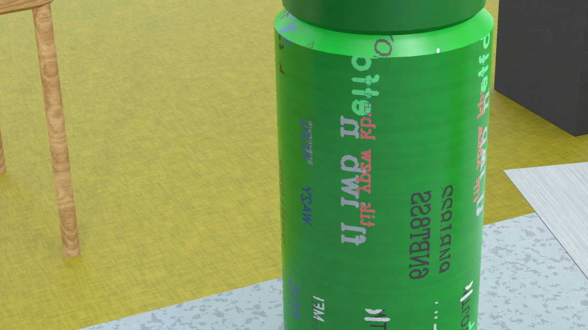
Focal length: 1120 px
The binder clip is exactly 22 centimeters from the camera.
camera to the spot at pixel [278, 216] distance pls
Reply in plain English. Along the camera's viewing axis, the spot at pixel [278, 216] is 195.7 centimeters out.
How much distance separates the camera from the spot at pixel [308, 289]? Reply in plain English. The spot at pixel [308, 289] is at a depth of 36.7 centimeters.
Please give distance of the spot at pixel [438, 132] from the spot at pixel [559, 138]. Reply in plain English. The Euclidean distance from the spot at pixel [438, 132] to the spot at pixel [559, 138] measures 195.7 centimeters.
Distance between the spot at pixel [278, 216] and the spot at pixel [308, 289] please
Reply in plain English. Between the spot at pixel [278, 216] and the spot at pixel [308, 289], the distance is 159.1 centimeters.
